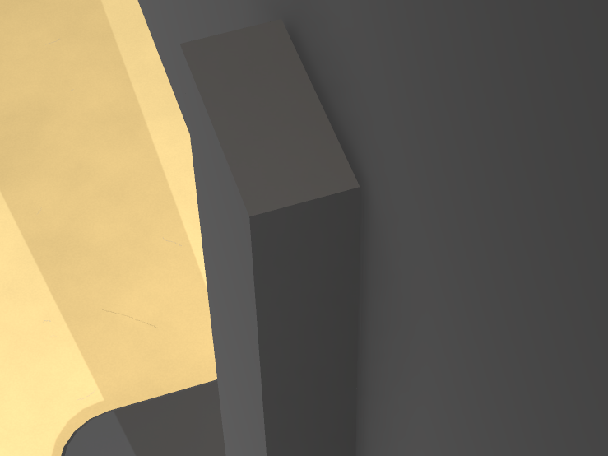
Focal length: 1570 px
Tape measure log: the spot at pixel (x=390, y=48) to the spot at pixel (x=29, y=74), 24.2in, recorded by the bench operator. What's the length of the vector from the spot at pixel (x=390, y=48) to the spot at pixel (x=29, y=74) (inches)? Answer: 24.2
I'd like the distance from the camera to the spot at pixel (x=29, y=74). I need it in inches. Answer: 37.5
